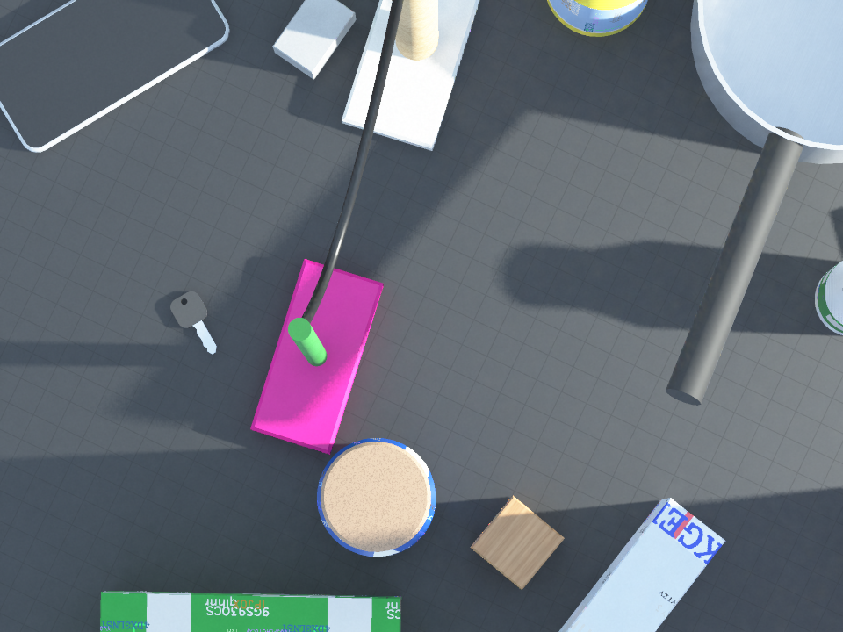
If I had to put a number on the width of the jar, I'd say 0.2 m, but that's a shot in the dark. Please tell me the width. Width-wise, the jar comes in at 0.07 m.
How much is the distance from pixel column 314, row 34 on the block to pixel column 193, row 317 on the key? The distance from pixel column 314, row 34 on the block to pixel column 193, row 317 on the key is 0.19 m.
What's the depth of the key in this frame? The camera is separated from the key by 2.11 m.
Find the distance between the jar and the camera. In camera coordinates, the jar has a depth of 2 m.
